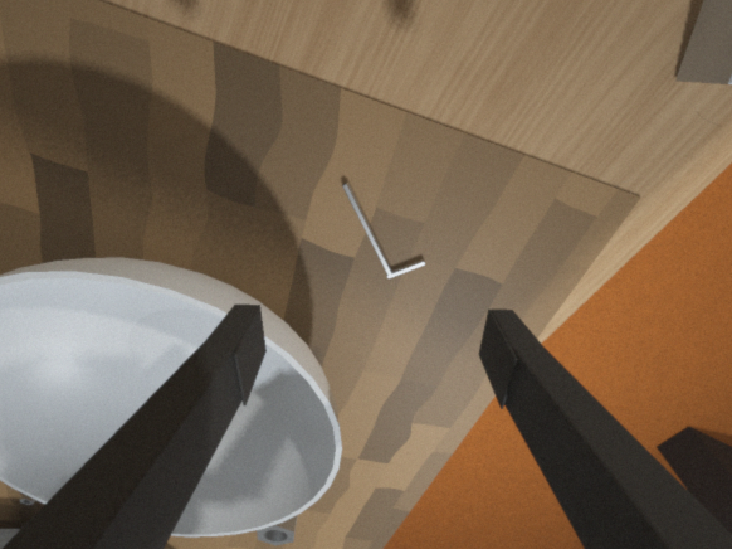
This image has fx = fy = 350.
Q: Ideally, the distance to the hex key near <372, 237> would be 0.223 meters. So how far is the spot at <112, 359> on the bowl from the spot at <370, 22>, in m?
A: 0.239
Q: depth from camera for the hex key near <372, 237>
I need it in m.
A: 0.182
